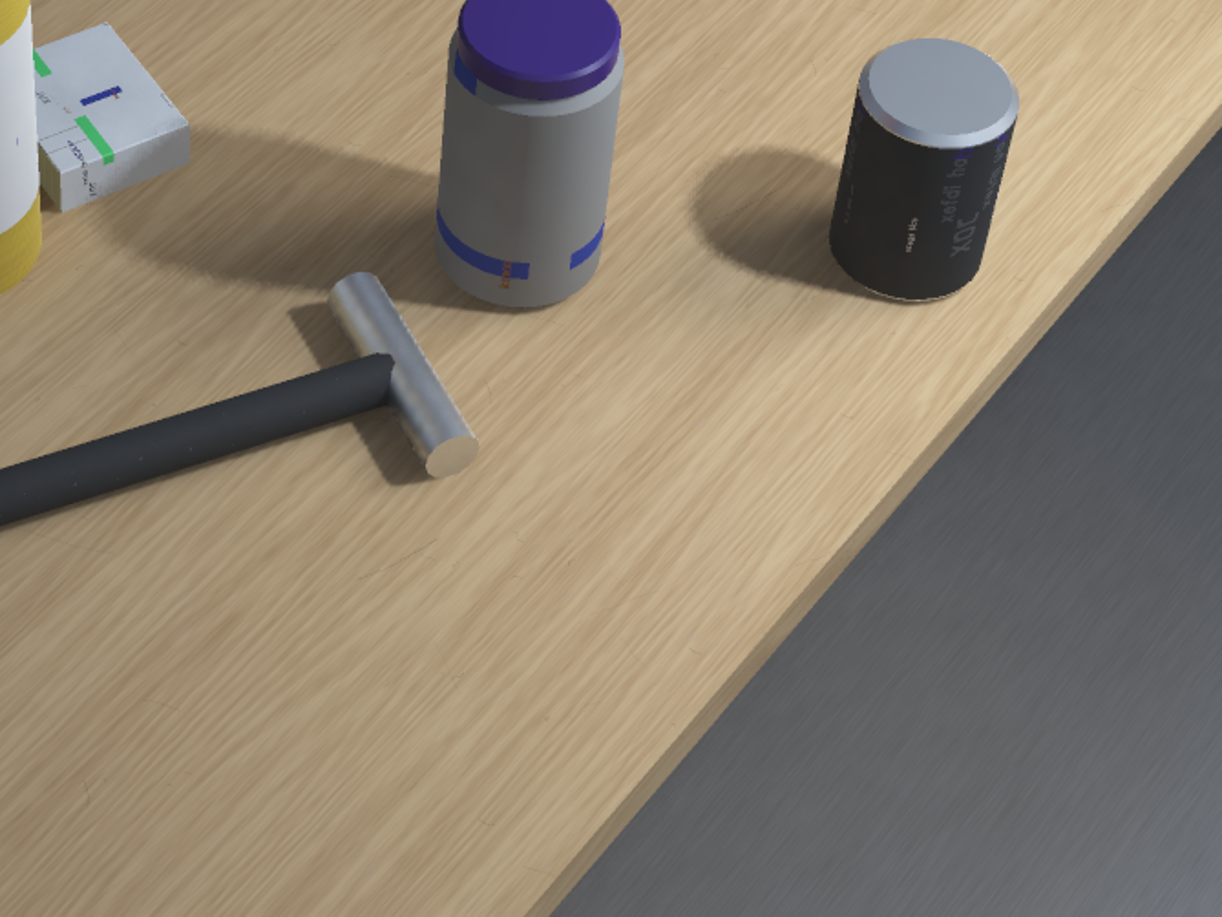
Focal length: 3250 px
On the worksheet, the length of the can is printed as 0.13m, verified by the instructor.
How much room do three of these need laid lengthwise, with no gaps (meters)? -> 0.39m.
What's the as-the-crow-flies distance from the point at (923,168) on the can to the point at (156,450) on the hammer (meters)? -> 0.39m.
